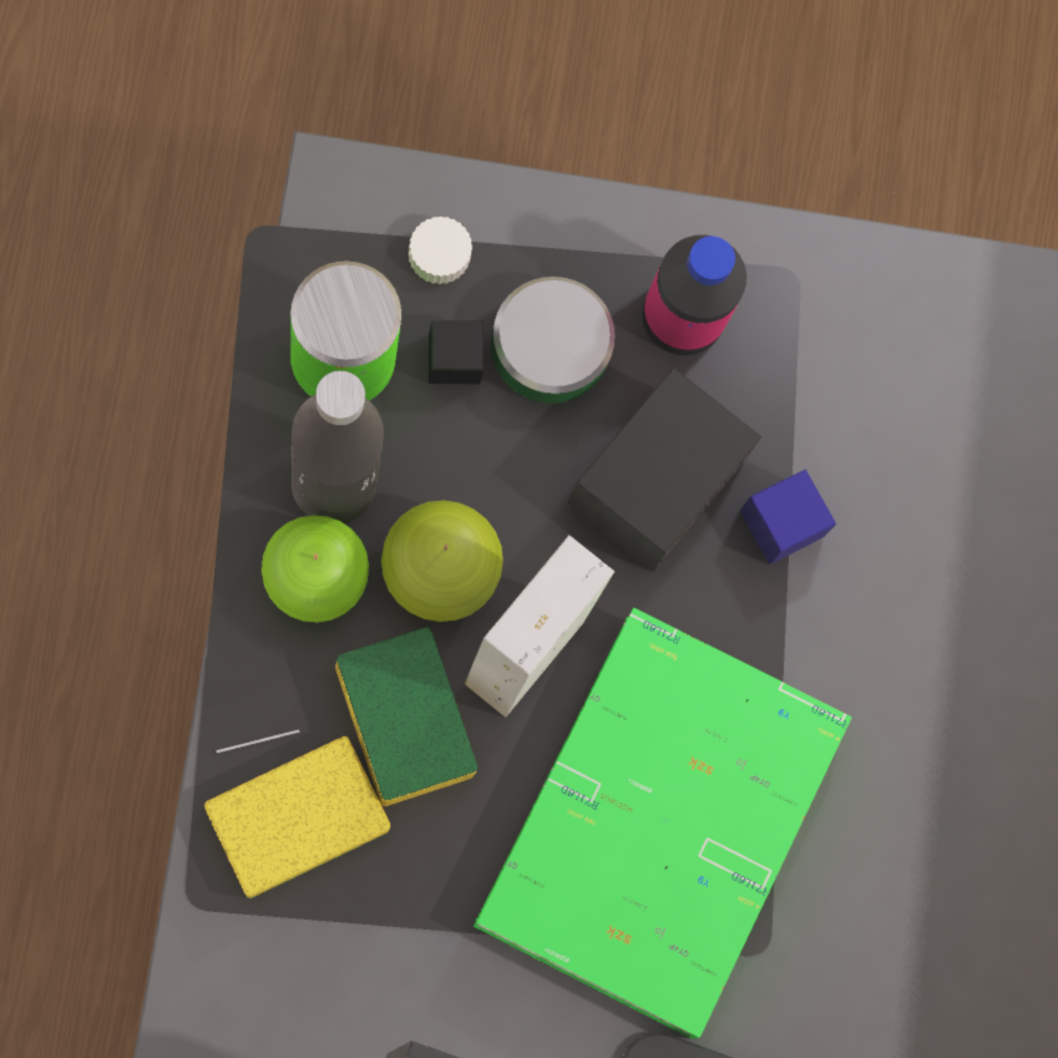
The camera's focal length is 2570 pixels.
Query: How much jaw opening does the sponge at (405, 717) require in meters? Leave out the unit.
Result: 0.07
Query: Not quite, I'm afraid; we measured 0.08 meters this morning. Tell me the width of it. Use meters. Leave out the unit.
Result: 0.08
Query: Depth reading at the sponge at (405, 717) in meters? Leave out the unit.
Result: 2.01
